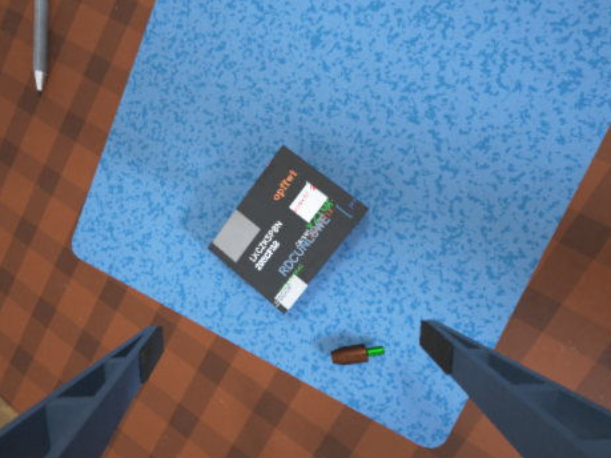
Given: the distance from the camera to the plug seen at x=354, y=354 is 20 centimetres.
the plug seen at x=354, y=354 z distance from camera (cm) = 20
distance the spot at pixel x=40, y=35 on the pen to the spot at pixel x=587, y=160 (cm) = 37.4
